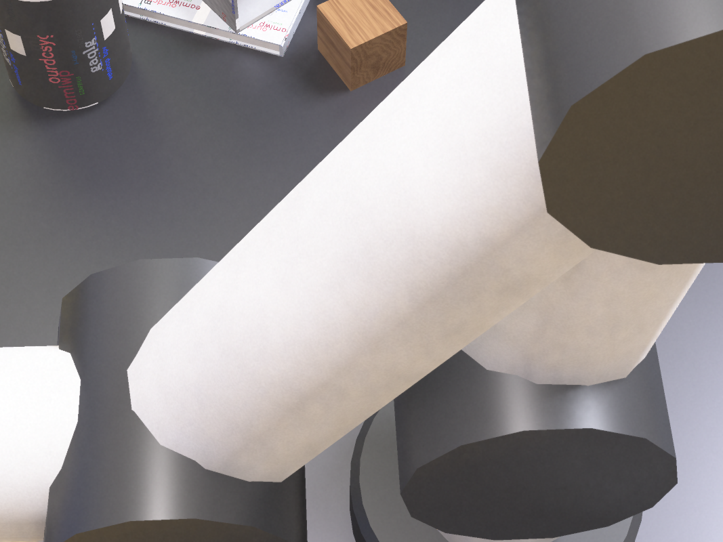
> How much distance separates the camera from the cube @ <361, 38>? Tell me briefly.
The camera is separated from the cube @ <361, 38> by 73.8 cm.
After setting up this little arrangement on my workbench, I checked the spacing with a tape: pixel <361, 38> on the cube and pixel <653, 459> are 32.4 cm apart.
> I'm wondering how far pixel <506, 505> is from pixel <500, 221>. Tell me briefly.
The vector from pixel <500, 221> to pixel <506, 505> has a length of 15.3 cm.
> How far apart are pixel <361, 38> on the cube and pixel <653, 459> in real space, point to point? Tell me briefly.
Measured in 3D, the distance from pixel <361, 38> on the cube to pixel <653, 459> is 32.4 cm.
